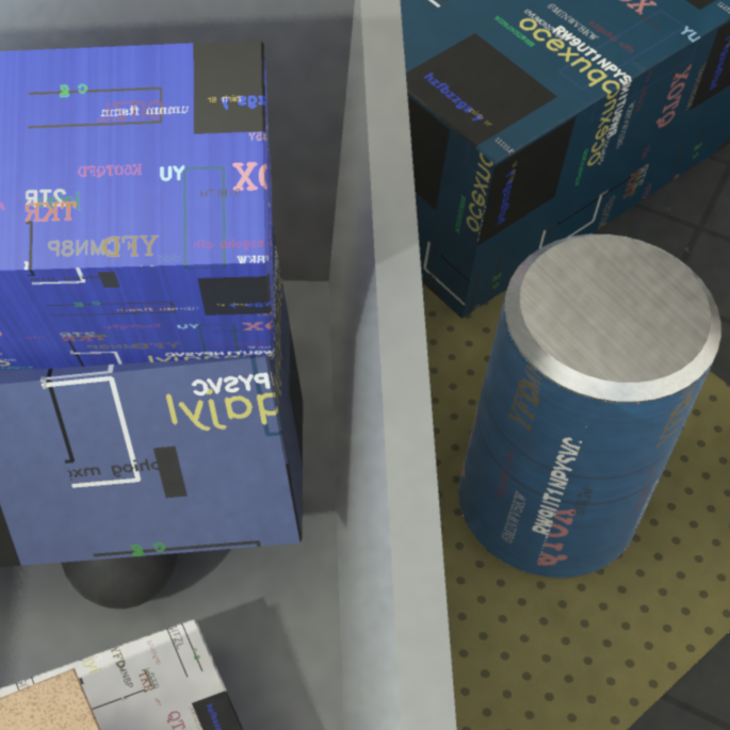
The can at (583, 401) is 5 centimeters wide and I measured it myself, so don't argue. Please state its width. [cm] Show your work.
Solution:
Actual size ≈ 5.0 cm (from the question)
There's nothing to calculate: the width is 5.0 cm.
